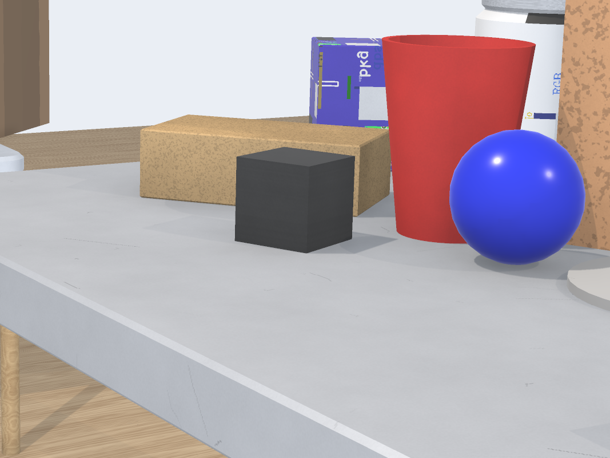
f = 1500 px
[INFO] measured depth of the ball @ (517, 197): 23.8 inches
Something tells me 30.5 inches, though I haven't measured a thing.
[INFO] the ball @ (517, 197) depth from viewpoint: 23.8 inches
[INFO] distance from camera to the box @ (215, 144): 29 inches
